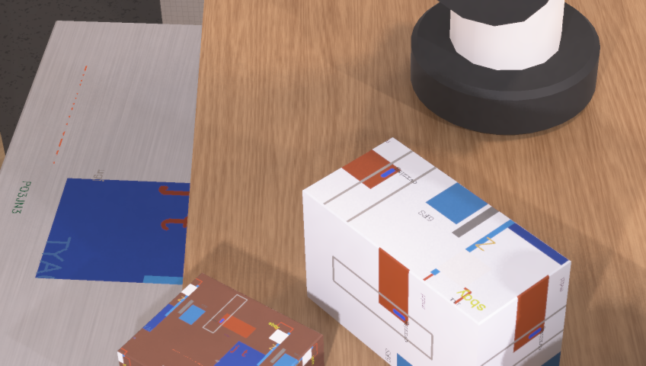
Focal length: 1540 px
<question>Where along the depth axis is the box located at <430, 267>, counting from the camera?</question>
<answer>Roughly 0.764 meters.</answer>
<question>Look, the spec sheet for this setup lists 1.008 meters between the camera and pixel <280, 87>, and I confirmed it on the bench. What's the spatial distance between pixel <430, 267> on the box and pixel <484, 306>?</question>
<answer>Roughly 0.037 meters.</answer>
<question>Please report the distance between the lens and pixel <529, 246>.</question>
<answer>Roughly 0.773 meters.</answer>
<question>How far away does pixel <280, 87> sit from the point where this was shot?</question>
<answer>1.008 meters.</answer>
